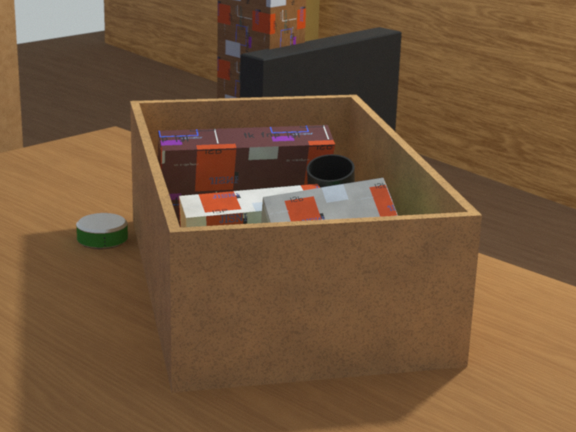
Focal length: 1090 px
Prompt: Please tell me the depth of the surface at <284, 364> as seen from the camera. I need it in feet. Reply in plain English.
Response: The distance from the camera to the surface at <284, 364> is 4.6 feet.

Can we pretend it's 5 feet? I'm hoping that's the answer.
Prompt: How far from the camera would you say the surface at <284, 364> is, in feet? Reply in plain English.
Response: The camera sees the surface at <284, 364> at a depth of 4.6 feet.

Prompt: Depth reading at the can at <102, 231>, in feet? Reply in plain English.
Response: The depth of the can at <102, 231> is 5.9 feet.

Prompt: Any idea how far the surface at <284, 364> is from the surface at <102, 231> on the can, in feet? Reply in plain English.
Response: As the crow flies, the surface at <102, 231> on the can to the surface at <284, 364> is 1.7 feet.

